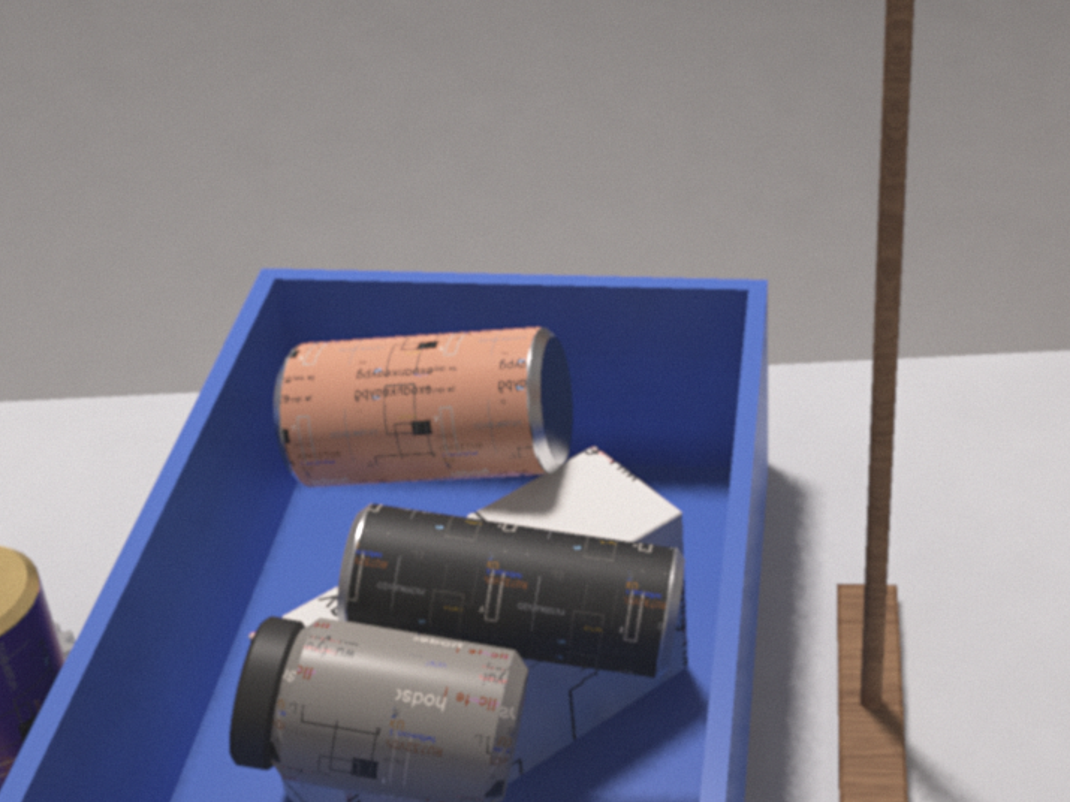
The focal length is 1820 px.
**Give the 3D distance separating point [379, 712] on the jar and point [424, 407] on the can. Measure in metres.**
0.176 m

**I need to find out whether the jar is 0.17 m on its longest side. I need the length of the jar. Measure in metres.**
0.101 m

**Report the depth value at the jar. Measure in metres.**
0.652 m

